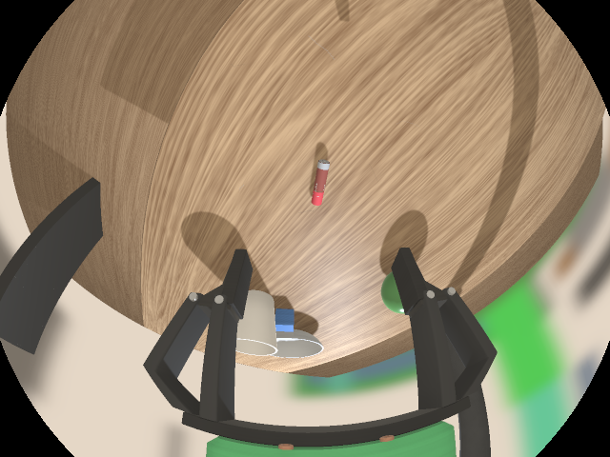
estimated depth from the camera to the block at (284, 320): 0.317 metres
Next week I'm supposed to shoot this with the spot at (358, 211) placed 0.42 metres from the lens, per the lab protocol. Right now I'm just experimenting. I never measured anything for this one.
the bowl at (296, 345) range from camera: 0.436 metres
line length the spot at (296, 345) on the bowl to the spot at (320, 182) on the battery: 0.416 metres
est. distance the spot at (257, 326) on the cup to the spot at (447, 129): 0.325 metres
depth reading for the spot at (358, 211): 0.212 metres
